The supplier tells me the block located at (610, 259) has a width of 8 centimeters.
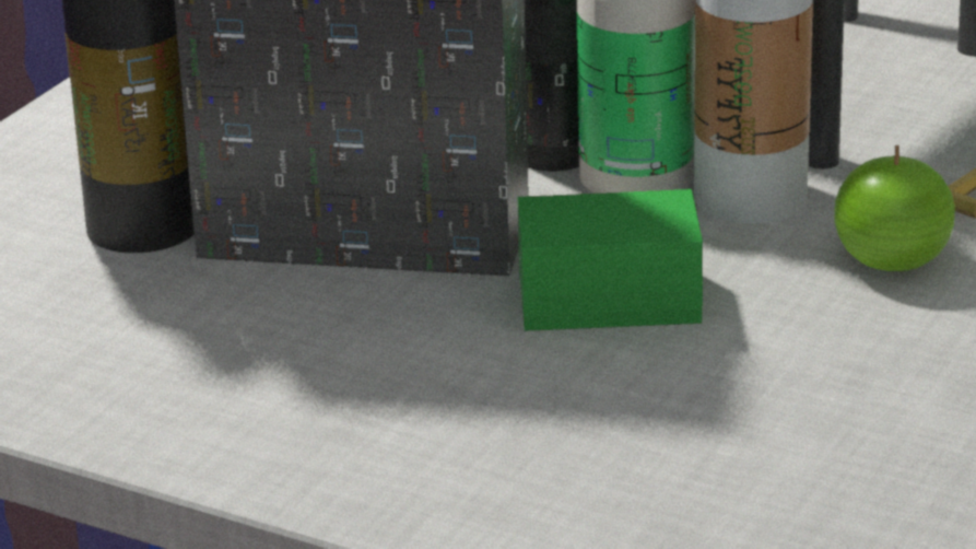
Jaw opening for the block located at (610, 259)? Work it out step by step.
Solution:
Actual size = 8.0 cm (given)
Answer: 8.0 cm
